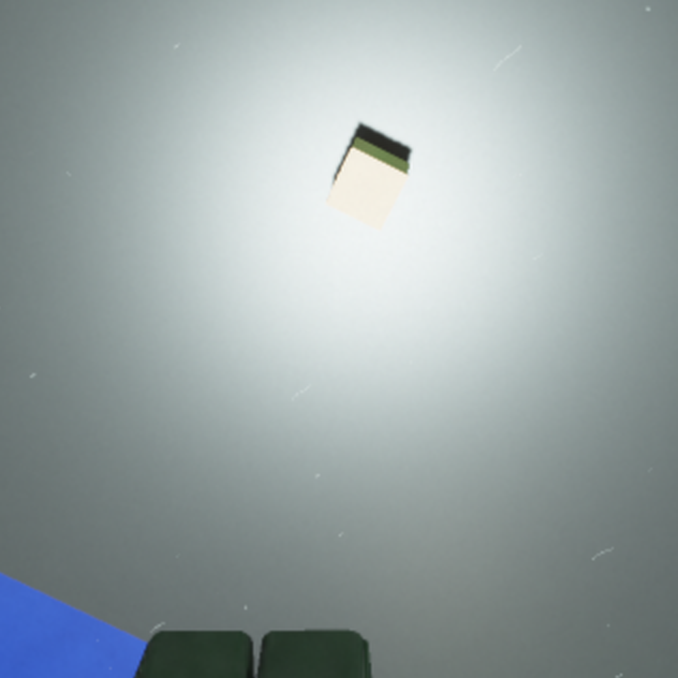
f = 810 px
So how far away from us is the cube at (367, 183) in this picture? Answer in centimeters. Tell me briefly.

Around 35.3 cm.

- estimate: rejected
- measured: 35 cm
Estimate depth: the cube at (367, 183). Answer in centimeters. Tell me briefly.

Using the given value, 35 cm.

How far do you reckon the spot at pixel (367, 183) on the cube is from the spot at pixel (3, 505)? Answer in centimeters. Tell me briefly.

It comes to 29 cm.

